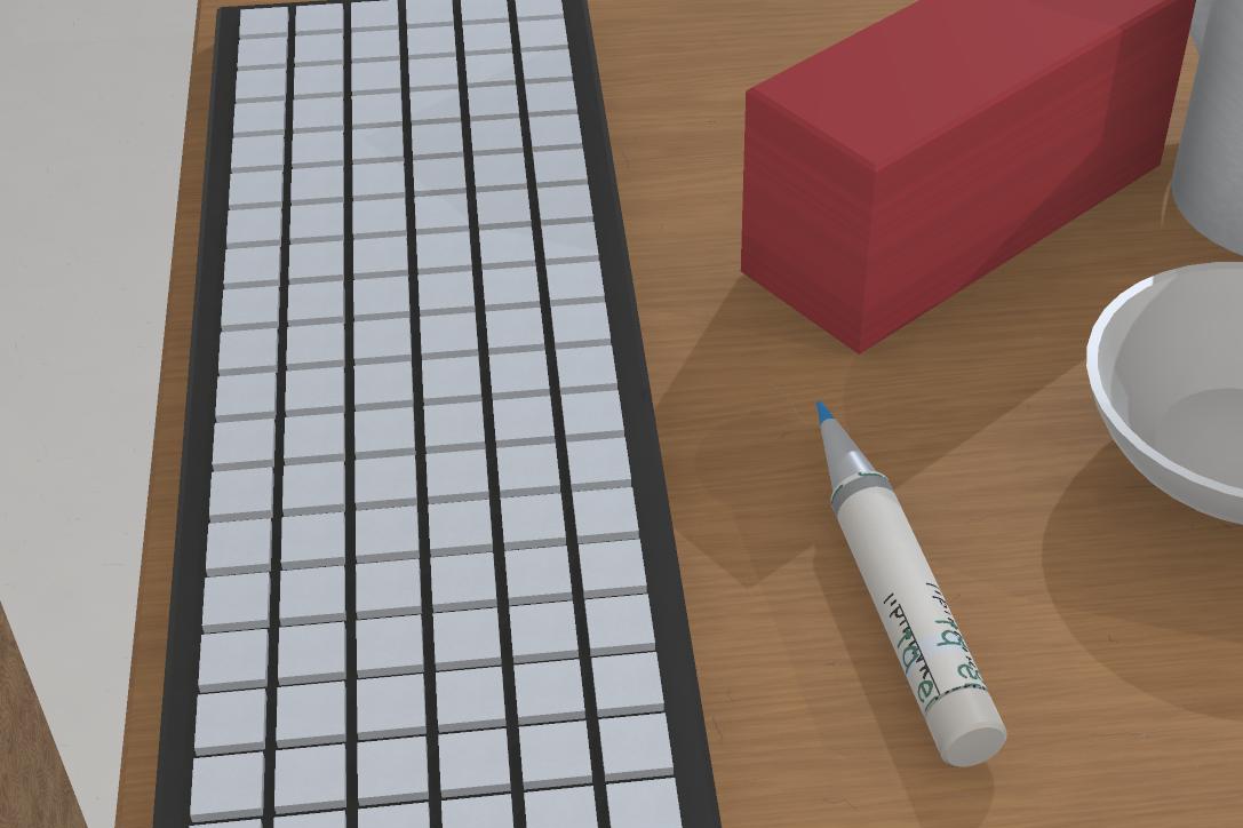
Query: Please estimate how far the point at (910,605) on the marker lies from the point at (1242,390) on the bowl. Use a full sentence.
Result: The distance from the point at (910,605) on the marker to the point at (1242,390) on the bowl is 140 millimeters.
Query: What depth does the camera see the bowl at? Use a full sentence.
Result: The bowl has a depth from the camera of 561 millimeters.
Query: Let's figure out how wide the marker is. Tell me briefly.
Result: The true width of the marker is 16 millimeters.
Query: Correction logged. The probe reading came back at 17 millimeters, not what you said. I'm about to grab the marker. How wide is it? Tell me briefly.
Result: The true width of the marker is 17 millimeters.
